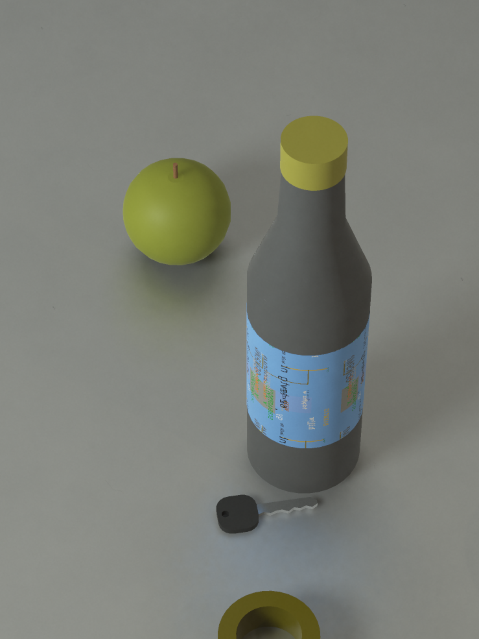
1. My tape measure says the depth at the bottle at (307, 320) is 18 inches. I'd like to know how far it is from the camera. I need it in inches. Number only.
18
